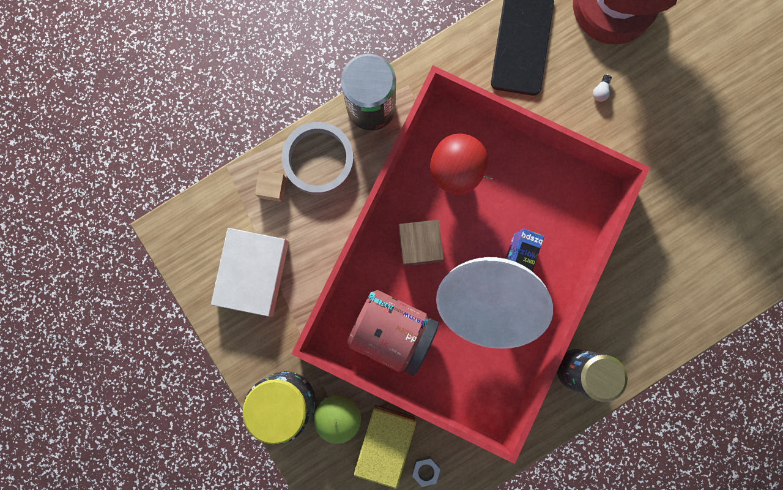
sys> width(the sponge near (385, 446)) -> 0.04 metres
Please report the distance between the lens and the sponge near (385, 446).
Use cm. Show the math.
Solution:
True size = 4.0 cm (your figure)
Endpoints: (364, 440), (407, 453)
Size in the image = √((407 − 364)² + (453 − 440)²) = 45 px
Focal length ≈ 740 px
Distance = focal length × true size / size in the image = 740 × 4.0 / 45 = 65.8 cm
